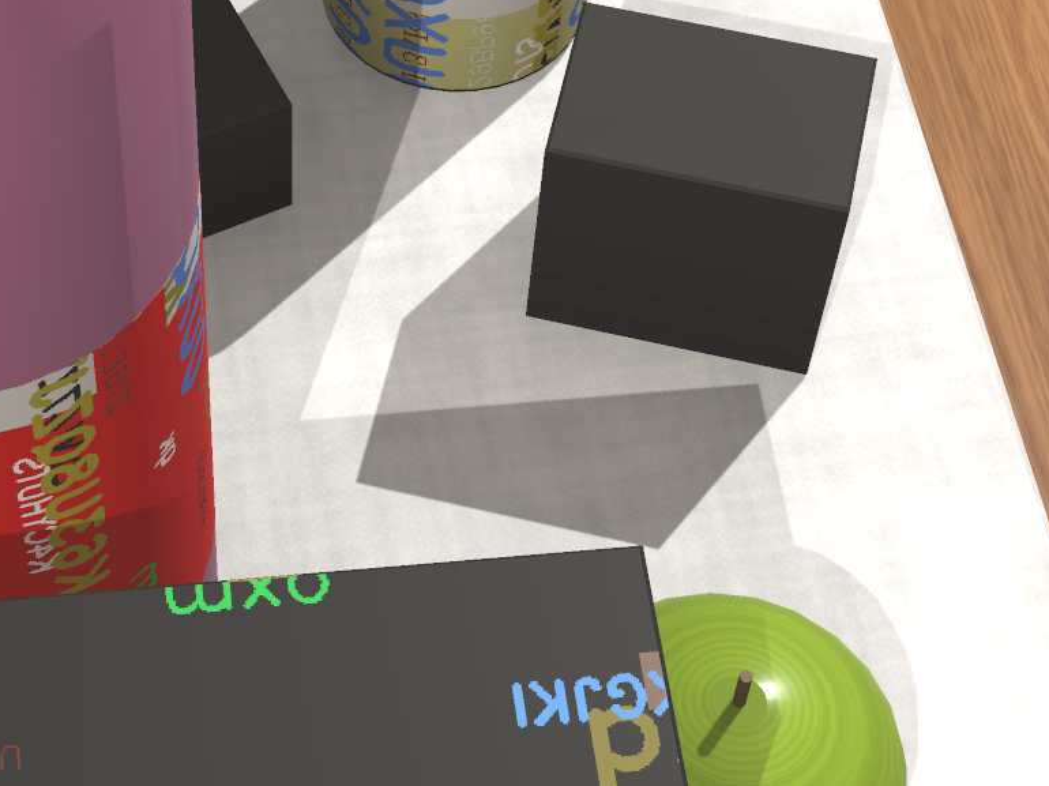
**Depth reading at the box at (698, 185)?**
It's roughly 61.4 cm from the lens.

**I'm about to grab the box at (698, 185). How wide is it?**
My estimate is 6.5 cm.

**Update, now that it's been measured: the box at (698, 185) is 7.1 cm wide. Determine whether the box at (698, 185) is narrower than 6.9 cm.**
no

